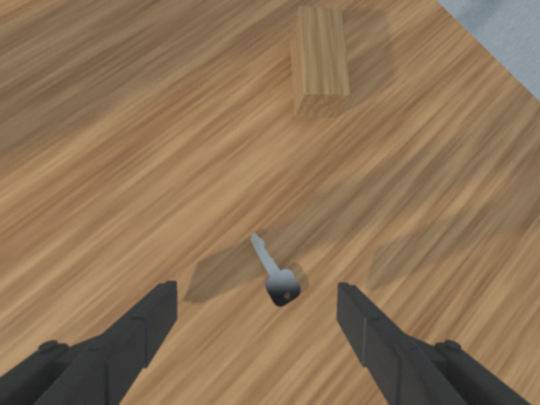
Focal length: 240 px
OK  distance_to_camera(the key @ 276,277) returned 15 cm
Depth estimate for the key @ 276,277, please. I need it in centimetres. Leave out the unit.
15

